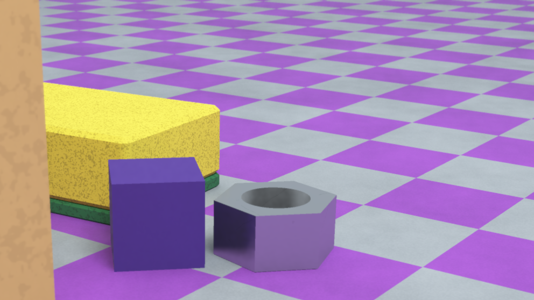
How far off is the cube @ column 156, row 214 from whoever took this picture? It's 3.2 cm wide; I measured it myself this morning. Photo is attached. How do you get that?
Real size = 3.2 cm (as stated)
Edges: (109, 215), (204, 212)
Size in pixels = √((204 - 109)² + (215 - 212)²) = 95 px
Focal length ≈ 980 px
Distance from the camera = focal length · real size / size in pixels = 980 · 3.2 / 95 = 33.0 cm
